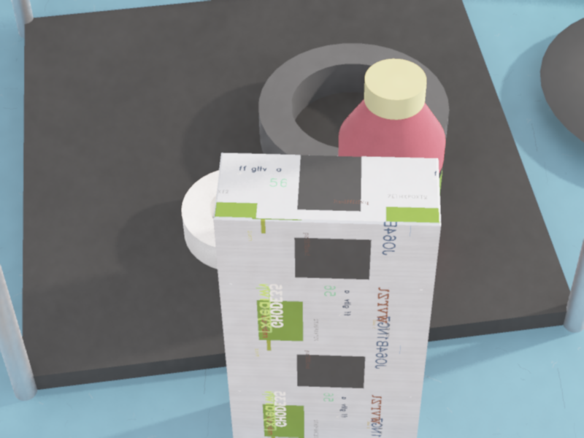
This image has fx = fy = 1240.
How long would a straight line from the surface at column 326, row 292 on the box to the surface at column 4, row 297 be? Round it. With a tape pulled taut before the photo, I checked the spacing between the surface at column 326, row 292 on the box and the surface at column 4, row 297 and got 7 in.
7 in
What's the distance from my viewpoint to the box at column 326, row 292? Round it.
22 in
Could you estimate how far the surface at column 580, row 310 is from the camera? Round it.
28 in
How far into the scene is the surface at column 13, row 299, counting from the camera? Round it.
29 in
